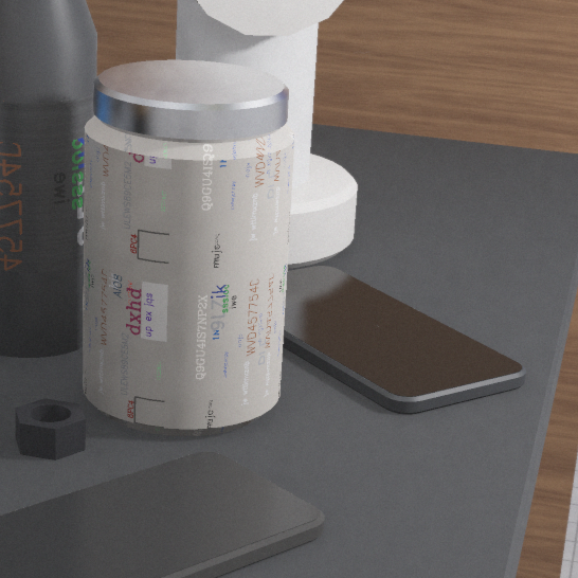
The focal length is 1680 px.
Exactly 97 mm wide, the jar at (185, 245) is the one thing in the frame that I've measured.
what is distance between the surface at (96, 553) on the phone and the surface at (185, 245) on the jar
roughly 161 mm
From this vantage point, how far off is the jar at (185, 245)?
roughly 772 mm
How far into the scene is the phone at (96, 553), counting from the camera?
roughly 689 mm
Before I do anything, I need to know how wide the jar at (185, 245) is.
97 mm
